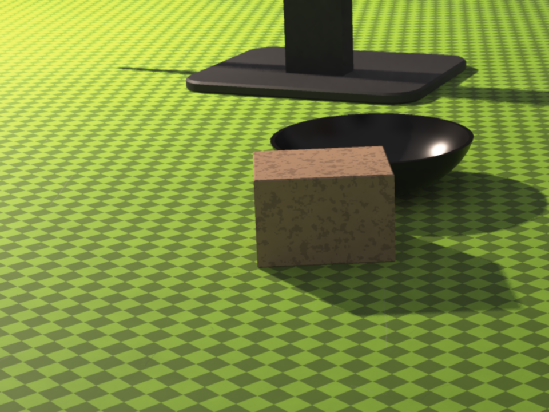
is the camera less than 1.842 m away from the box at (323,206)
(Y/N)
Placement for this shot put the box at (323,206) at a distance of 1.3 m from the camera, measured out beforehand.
Y
